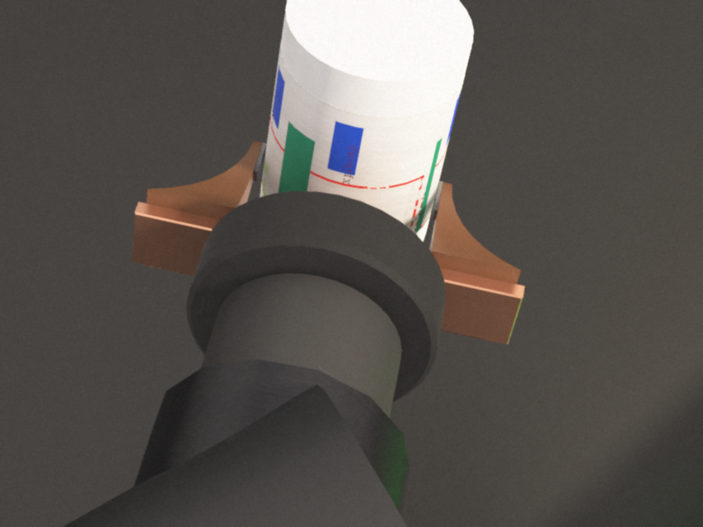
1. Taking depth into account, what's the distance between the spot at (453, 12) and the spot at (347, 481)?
Roughly 7.9 inches in a straight line.
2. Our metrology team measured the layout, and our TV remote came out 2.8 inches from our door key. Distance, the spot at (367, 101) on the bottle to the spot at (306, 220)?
About 1.9 inches.
